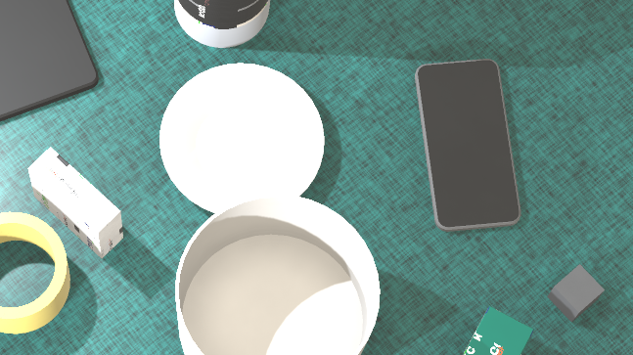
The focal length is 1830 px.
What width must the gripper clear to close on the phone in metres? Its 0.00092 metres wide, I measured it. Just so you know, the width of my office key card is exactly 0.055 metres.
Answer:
0.00092 metres can't be right. It looks like about 0.08 metres.
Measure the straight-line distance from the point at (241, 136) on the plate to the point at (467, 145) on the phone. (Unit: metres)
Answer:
0.2 metres.
